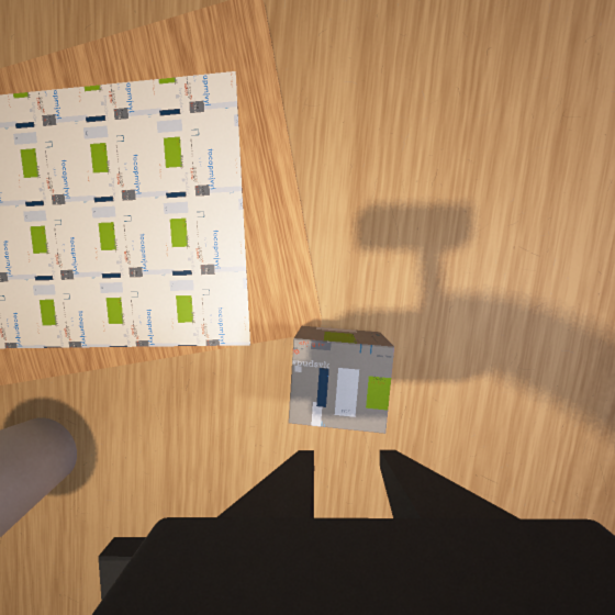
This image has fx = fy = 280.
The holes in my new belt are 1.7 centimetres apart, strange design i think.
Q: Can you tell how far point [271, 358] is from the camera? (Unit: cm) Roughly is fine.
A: 23 centimetres
